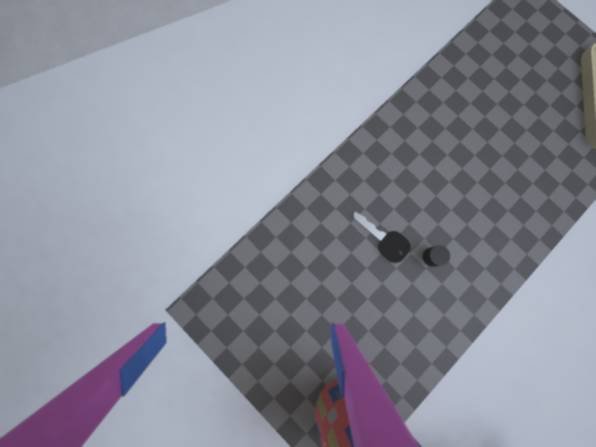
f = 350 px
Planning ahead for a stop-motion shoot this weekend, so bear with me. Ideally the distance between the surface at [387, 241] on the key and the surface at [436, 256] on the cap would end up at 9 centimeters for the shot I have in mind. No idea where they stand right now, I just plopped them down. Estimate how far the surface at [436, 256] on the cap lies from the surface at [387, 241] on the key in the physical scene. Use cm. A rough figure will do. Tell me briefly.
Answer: About 4 centimeters apart.
